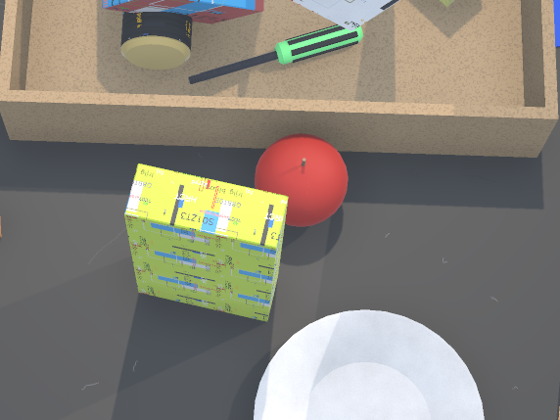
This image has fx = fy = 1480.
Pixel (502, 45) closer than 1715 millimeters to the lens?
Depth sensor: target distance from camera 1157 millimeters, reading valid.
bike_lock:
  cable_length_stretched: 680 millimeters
Yep
